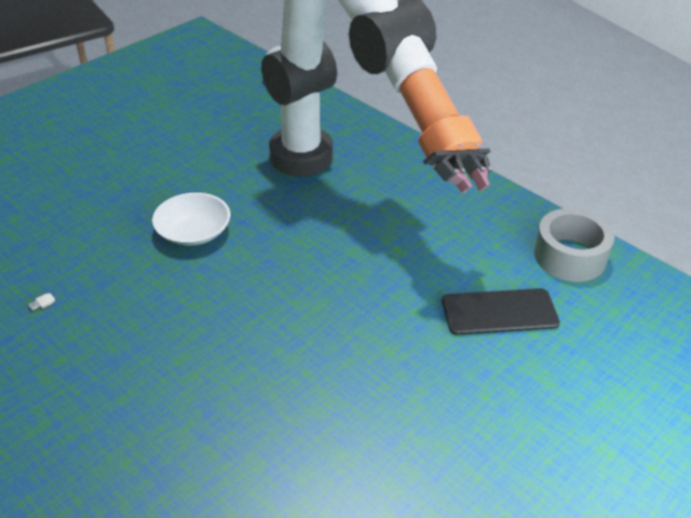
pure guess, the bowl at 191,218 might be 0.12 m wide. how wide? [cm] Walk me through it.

Distance from the camera ≈ 120.2 cm
Edge pixels: (153, 219), (228, 219)
Size in the image = 228 - 153 = 75 px
Focal length ≈ 820 px
Physical size = distance from the camera · size in the image / focal length = 120.2 · 75 / 820 = 11.0 cm
